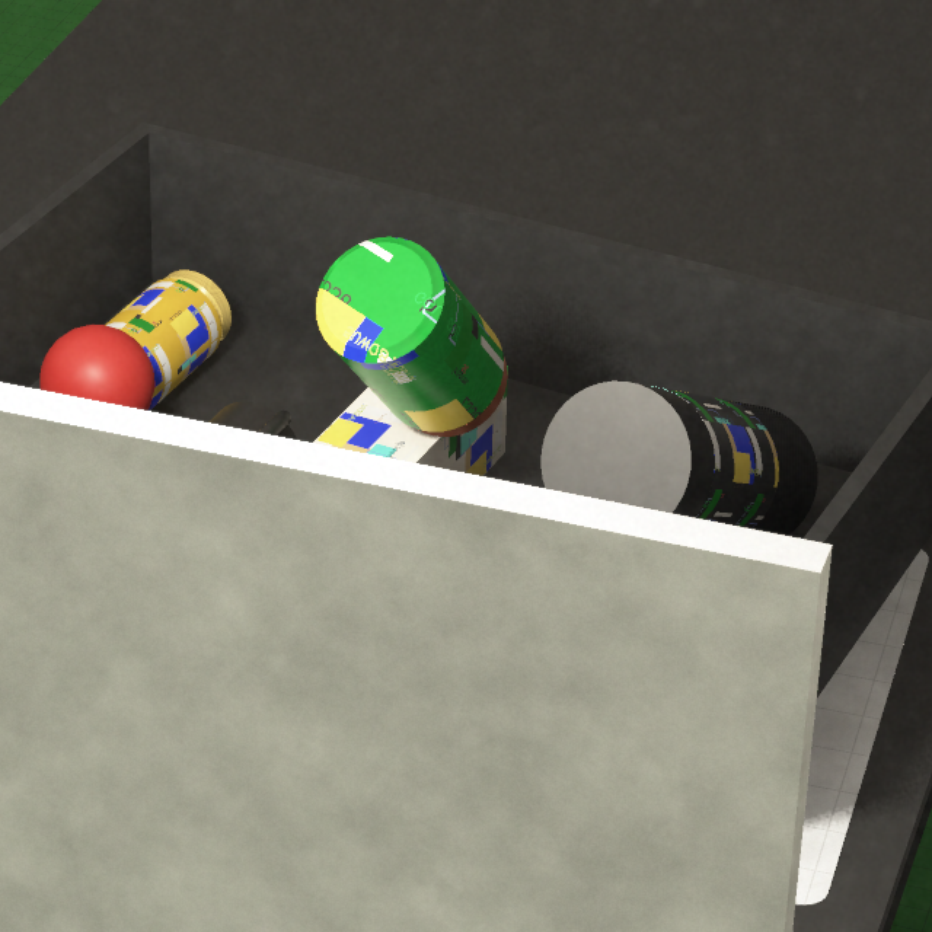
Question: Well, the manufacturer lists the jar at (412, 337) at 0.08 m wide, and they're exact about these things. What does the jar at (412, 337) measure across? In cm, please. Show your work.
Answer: Physical size ≈ 8.0 cm (as stated)
No estimate is needed, so the answer is 8.0 cm.
